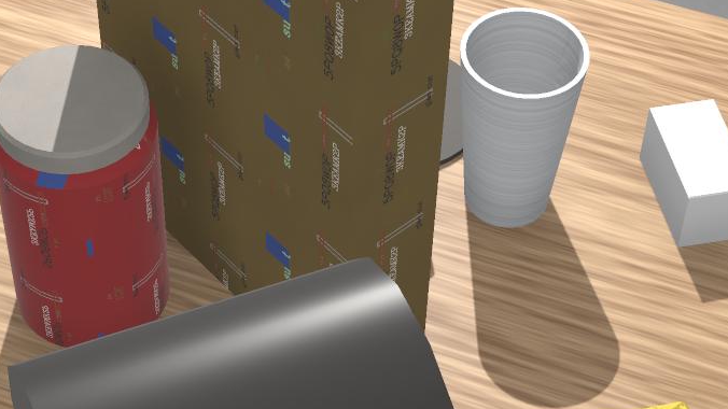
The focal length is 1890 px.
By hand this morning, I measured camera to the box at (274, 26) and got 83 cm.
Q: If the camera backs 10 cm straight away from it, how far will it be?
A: 93 cm
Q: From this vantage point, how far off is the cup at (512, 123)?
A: approx. 98.1 cm
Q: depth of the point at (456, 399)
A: approx. 97.9 cm
